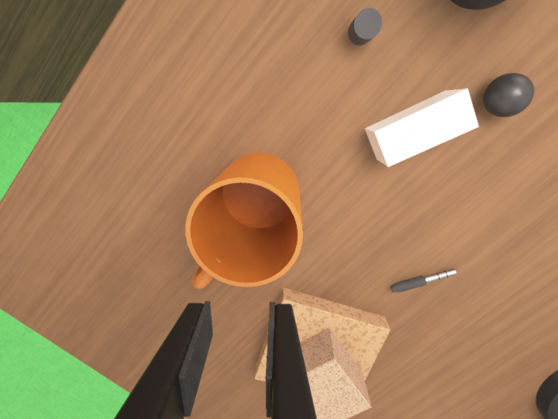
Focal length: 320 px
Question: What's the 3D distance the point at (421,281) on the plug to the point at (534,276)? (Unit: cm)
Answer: roughly 11 cm

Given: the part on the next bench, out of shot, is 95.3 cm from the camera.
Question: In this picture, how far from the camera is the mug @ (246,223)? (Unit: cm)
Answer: Close to 29.9 cm.

